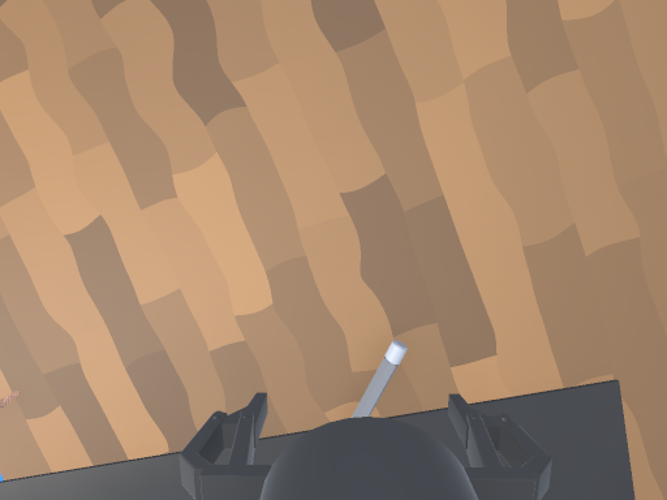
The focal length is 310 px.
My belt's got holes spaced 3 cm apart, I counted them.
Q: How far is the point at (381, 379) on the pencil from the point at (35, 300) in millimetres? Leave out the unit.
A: 237
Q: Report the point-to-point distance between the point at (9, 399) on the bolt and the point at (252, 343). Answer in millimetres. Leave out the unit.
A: 179
